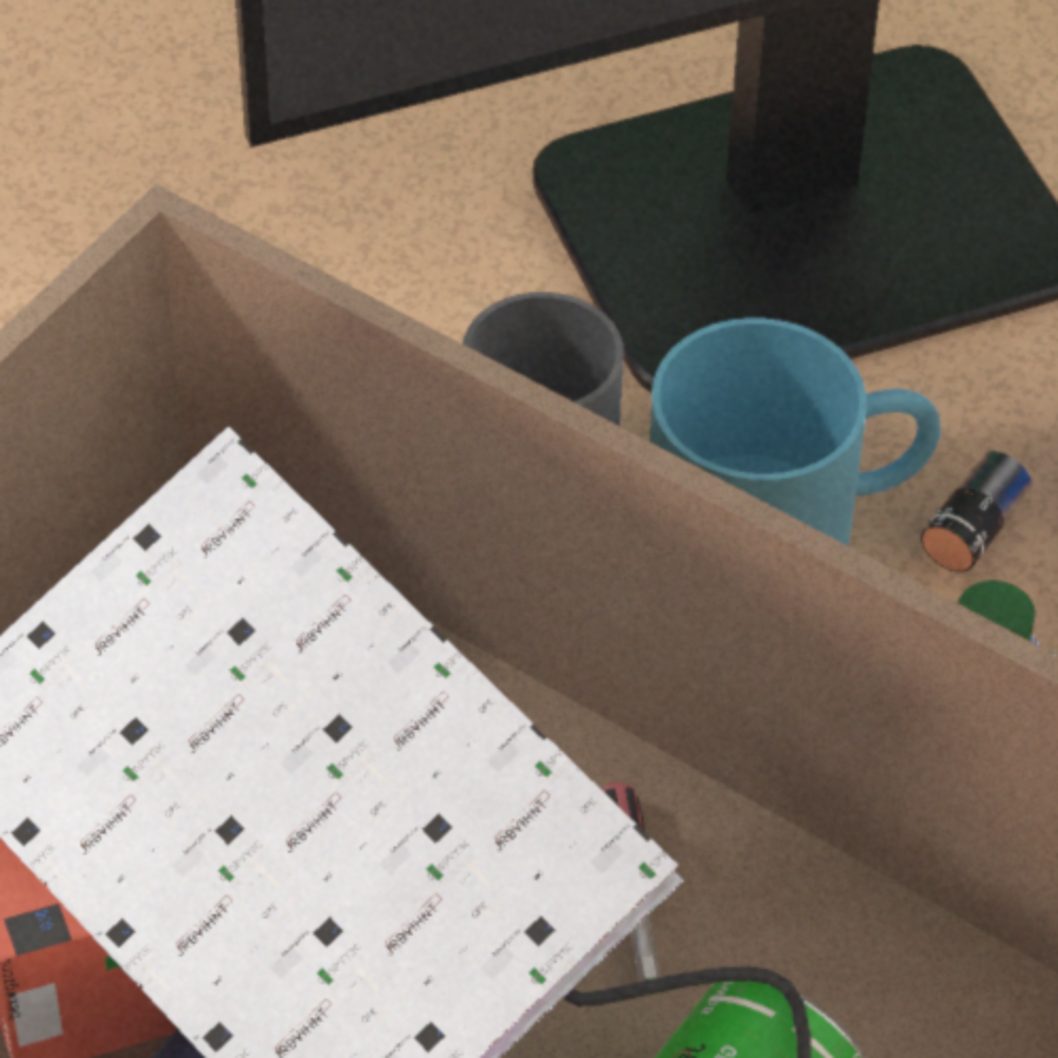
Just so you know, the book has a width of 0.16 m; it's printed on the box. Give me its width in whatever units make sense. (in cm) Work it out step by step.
True size = 16.0 cm (as stated)
So the width is 16.0 cm.
